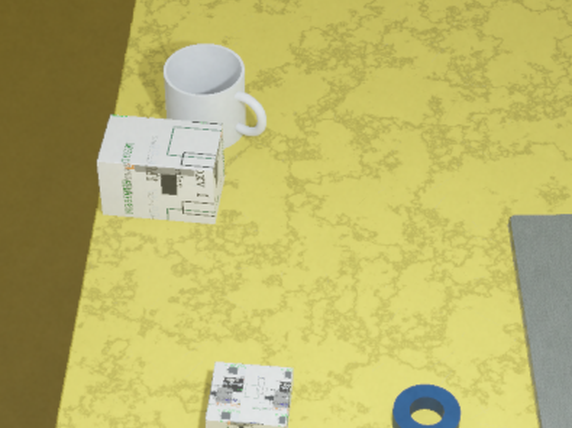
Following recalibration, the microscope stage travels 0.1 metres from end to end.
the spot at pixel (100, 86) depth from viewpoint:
3.2 metres
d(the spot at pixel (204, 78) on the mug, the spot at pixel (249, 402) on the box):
0.4 metres
